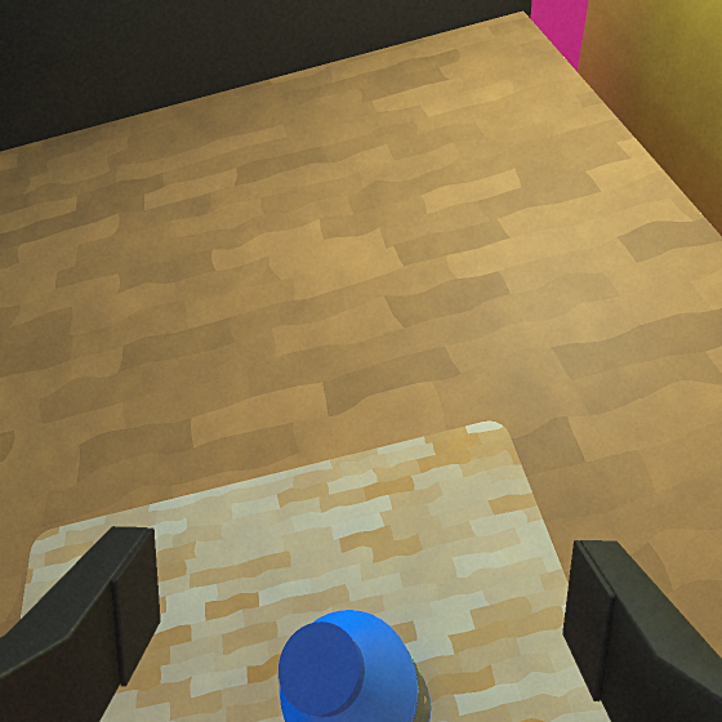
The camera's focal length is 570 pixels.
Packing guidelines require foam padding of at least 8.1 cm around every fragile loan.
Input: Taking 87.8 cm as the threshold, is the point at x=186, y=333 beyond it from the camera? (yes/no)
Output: No
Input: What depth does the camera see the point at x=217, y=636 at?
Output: 40.2 cm
